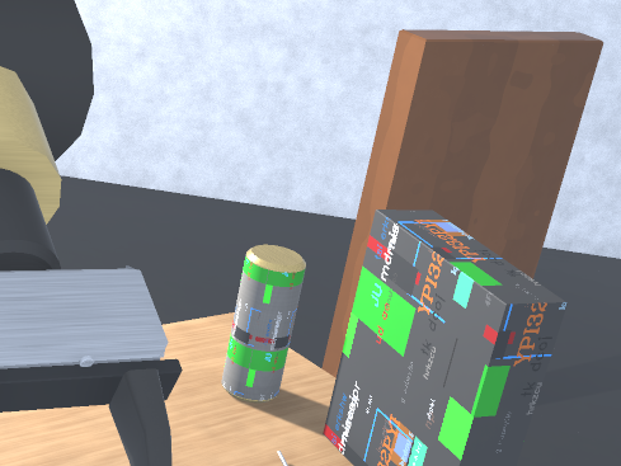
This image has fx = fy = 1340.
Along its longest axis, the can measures 5.5 inches.
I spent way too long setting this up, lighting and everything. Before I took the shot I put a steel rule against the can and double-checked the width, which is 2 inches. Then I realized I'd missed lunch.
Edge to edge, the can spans 2 inches.
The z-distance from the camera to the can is 45.6 inches.
